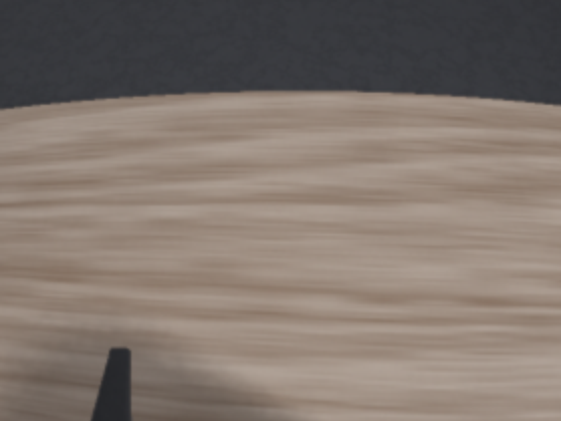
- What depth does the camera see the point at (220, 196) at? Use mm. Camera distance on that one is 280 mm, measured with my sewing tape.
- 280 mm
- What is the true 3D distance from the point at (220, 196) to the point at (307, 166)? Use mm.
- 51 mm
